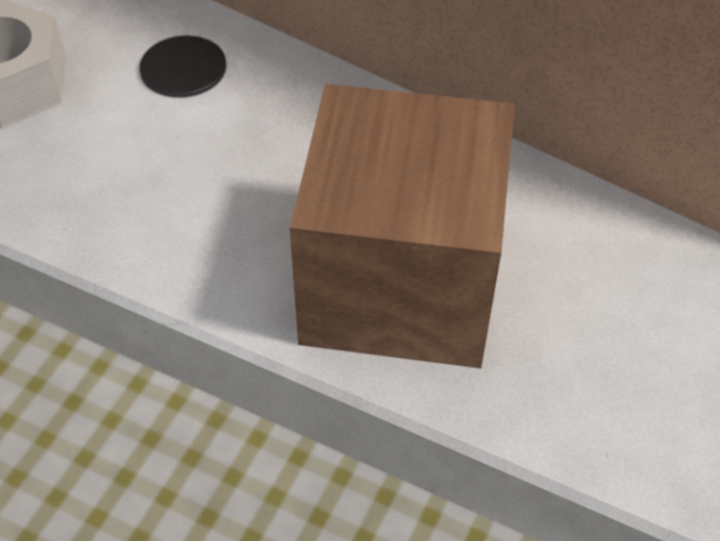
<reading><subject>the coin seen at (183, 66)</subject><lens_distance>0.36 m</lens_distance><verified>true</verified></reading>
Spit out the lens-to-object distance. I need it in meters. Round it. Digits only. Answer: 0.36
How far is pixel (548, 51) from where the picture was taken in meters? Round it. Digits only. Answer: 0.31
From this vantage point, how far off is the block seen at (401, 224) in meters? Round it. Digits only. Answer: 0.26
